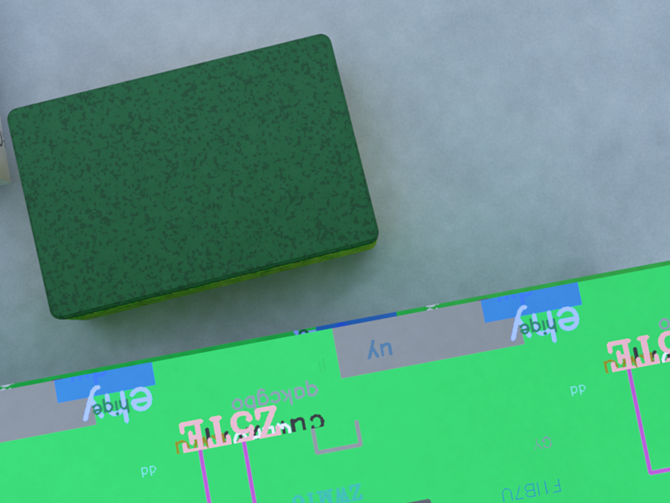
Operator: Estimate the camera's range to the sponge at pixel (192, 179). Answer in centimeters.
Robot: 30.9
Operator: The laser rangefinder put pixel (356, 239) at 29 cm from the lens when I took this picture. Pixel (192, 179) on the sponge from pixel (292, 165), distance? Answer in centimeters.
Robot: 2.9
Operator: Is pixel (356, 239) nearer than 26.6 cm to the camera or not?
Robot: No
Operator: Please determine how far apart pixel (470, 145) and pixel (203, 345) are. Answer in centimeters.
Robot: 10.6
